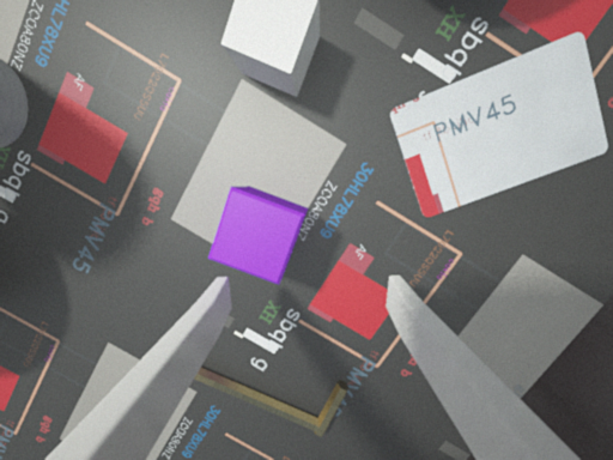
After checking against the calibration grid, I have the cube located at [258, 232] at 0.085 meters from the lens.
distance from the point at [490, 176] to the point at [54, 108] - 0.17 meters.
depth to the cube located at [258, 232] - 0.085 meters.
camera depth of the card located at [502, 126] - 0.098 meters.
